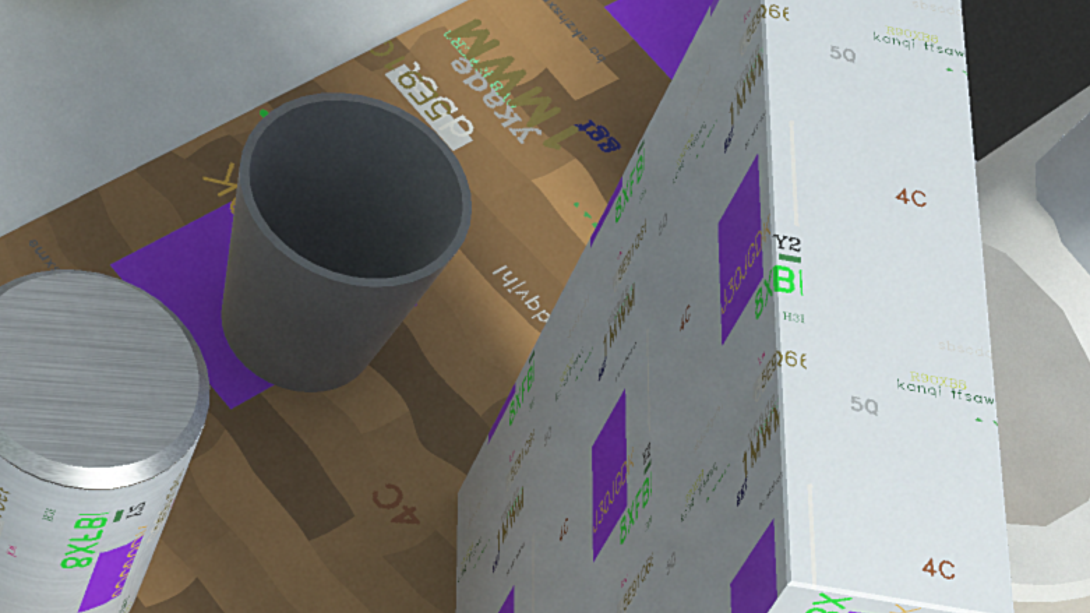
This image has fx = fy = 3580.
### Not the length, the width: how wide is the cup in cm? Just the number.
6.8

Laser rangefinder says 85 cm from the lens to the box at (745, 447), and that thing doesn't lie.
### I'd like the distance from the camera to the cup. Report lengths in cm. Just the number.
116.3

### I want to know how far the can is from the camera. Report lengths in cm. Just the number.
98.6

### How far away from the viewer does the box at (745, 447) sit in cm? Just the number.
85

